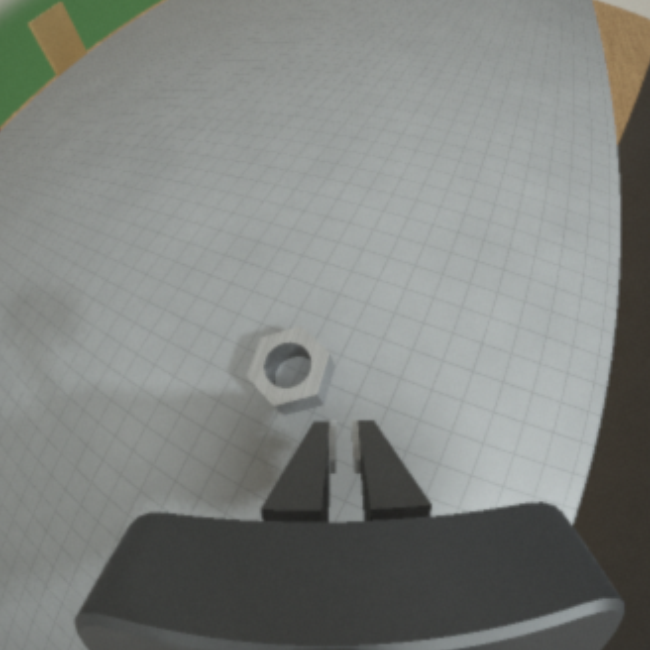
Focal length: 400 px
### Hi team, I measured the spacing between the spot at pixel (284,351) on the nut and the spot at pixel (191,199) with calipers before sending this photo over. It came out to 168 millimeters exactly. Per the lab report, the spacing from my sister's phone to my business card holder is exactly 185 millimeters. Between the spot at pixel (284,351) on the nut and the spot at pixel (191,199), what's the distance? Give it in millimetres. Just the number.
168

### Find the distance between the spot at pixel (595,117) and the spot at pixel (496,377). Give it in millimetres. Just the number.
290

